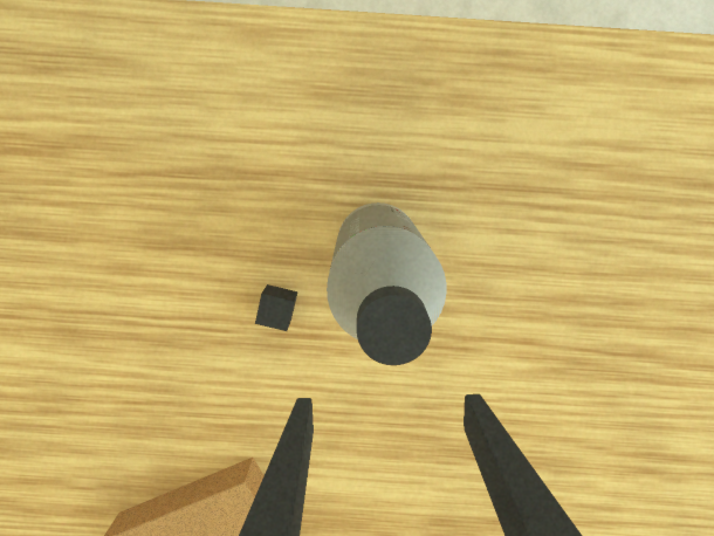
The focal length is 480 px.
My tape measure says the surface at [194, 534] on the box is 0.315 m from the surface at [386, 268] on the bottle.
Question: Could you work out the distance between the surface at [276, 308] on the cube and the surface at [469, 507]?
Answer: 0.25 m

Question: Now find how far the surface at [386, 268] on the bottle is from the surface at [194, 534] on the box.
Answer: 0.315 m

